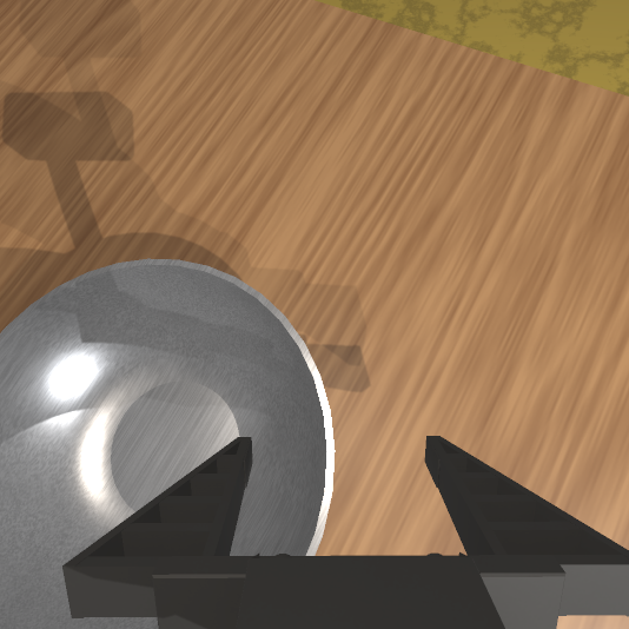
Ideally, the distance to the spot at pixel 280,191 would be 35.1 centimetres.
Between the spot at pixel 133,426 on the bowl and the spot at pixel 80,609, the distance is 12.3 centimetres.
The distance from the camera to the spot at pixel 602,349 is 20.7 centimetres.
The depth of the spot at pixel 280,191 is 25.4 centimetres.
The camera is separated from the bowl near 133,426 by 21.6 centimetres.
